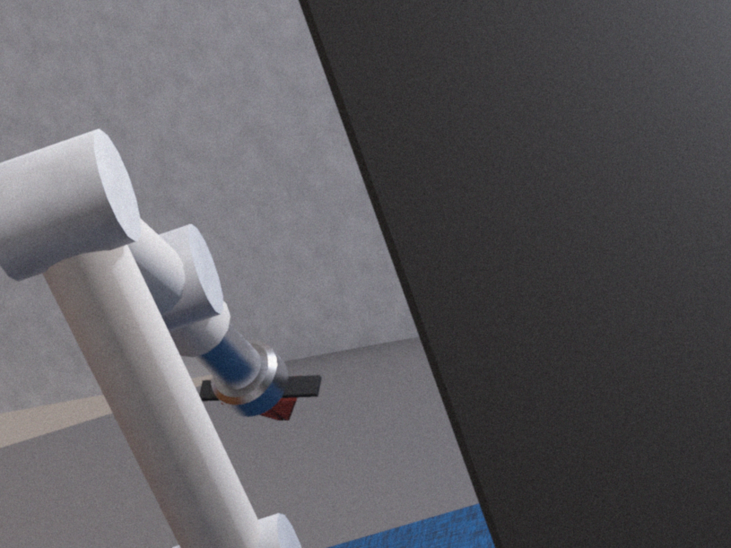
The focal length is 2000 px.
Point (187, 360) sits 615.6 cm from the camera.
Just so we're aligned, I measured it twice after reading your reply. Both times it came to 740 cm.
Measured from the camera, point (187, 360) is 740 cm away.
